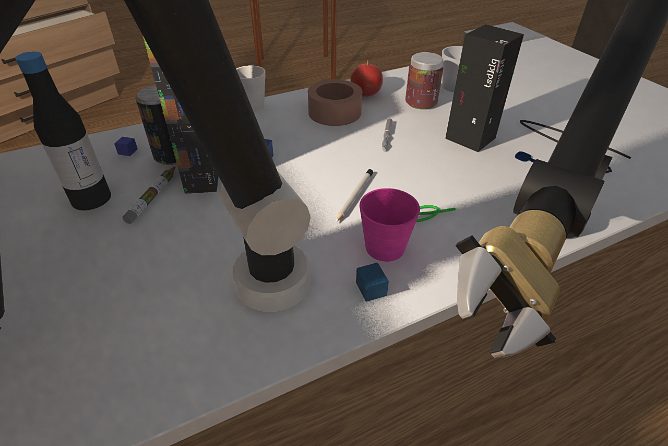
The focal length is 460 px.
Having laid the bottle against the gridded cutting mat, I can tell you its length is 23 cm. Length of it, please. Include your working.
Physical size = 23.0 cm (from the question)
No estimate is needed, so the answer is 23.0 cm.
